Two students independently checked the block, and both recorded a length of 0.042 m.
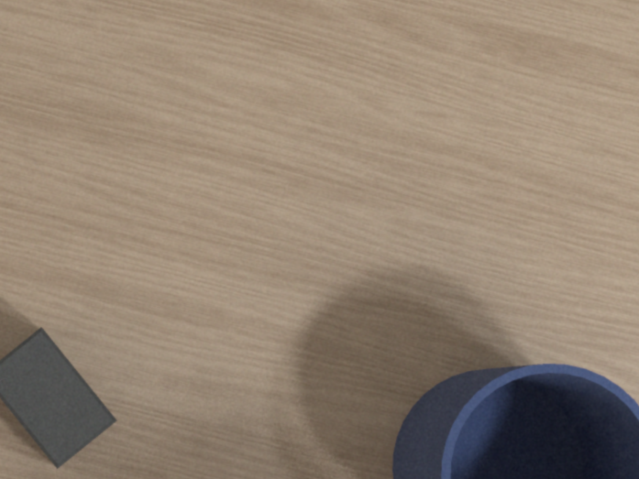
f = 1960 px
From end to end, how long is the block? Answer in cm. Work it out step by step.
True span = 4.2 cm (as stated)
No estimate is needed, so the answer is 4.2 cm.
